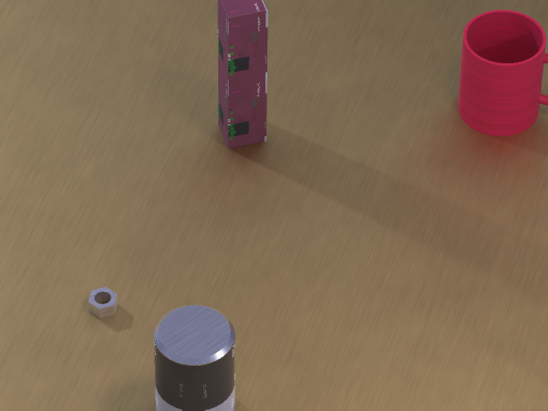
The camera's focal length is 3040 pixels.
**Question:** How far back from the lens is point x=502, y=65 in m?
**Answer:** approx. 3.05 metres

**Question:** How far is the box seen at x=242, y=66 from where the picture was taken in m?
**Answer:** approx. 3.02 metres

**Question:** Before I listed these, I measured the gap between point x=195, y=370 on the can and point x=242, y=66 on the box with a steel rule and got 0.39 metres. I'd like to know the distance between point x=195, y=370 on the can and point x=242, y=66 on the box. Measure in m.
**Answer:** 0.39 metres

